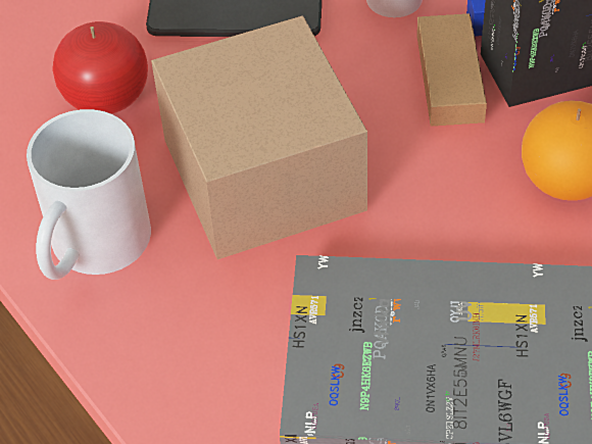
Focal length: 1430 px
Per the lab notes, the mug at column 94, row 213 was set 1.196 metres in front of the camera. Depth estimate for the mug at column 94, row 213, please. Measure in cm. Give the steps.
Depth = 119.6 cm, as given
Answer: 119.6 cm
